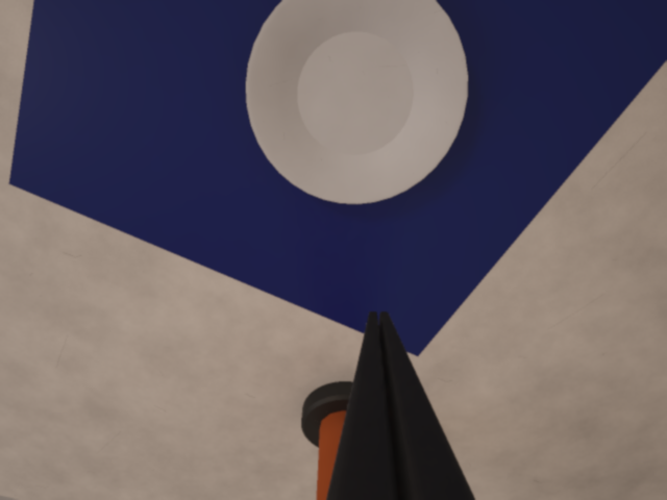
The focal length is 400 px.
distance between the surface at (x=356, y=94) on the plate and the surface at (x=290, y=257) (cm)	13.9
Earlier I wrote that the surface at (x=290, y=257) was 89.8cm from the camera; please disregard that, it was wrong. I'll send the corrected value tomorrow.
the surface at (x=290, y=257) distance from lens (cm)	33.6
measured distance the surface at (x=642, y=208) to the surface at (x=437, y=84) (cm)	19.5
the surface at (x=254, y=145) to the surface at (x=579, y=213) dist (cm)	25.5
